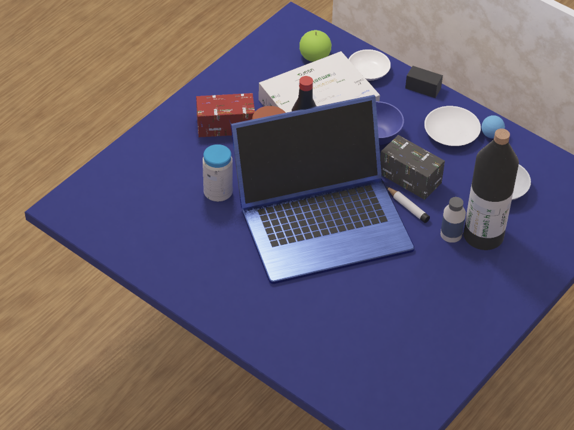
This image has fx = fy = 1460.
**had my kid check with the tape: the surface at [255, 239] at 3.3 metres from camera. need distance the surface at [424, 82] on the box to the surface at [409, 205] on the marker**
~0.39 metres

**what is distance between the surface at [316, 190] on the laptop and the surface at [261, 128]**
~0.21 metres

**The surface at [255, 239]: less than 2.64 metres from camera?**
no

